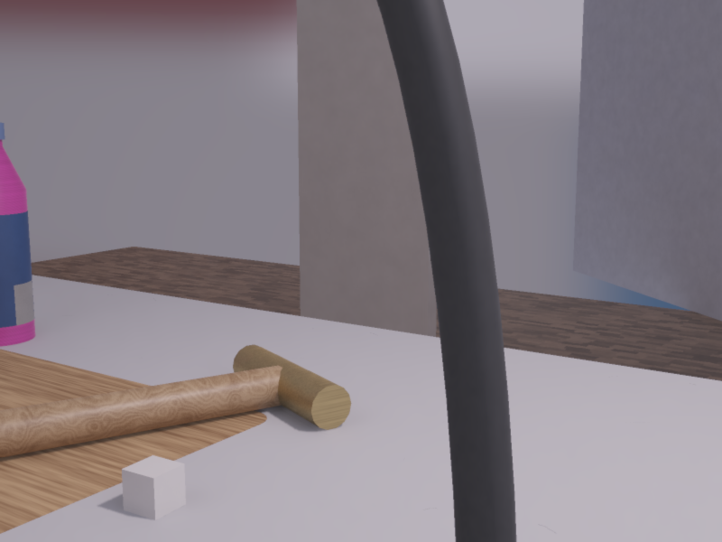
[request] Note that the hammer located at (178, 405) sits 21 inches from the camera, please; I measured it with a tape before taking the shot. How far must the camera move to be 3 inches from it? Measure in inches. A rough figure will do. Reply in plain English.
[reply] That would be 18 inches.
